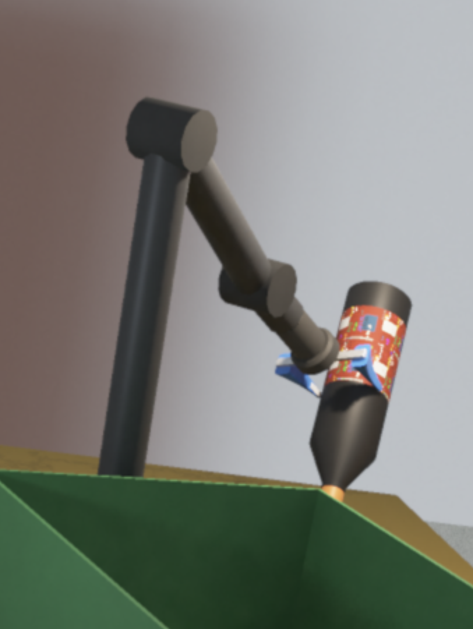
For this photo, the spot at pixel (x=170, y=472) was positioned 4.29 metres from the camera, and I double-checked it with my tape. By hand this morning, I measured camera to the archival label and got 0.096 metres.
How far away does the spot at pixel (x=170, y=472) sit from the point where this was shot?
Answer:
4.29 metres
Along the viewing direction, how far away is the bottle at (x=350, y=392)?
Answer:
3.57 metres
